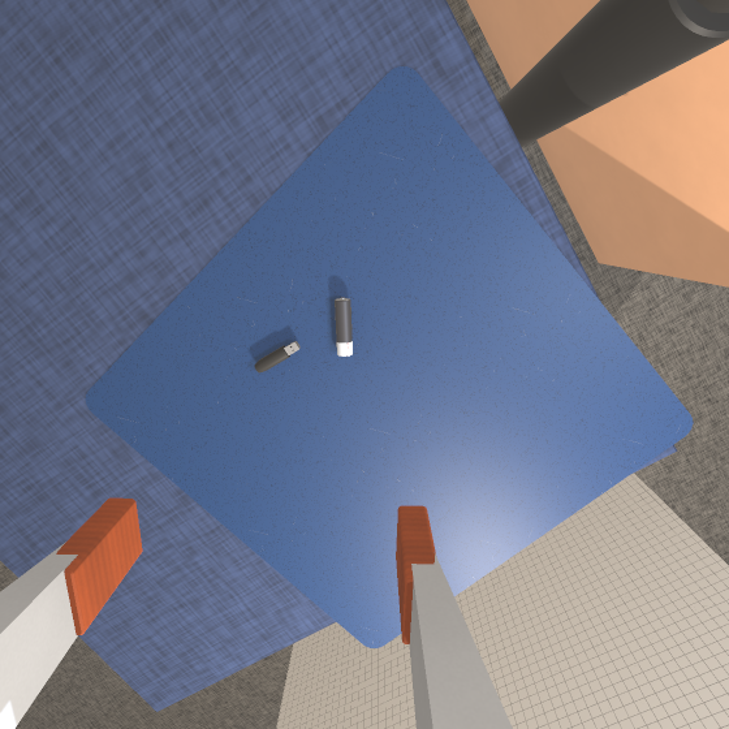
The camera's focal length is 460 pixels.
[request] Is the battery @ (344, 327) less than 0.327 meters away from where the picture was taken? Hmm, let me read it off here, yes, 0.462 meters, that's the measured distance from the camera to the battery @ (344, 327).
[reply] No
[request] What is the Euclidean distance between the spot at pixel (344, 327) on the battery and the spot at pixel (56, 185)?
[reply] 0.309 meters
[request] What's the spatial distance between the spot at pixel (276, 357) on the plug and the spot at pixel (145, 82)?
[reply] 0.276 meters
